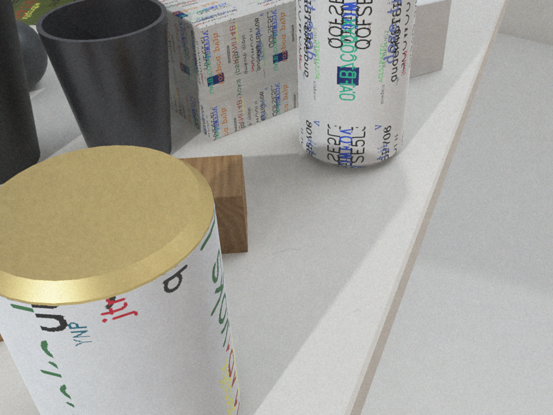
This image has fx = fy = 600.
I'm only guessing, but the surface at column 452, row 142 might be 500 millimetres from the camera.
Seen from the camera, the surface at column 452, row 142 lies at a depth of 415 millimetres.
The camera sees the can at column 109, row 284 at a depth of 159 millimetres.
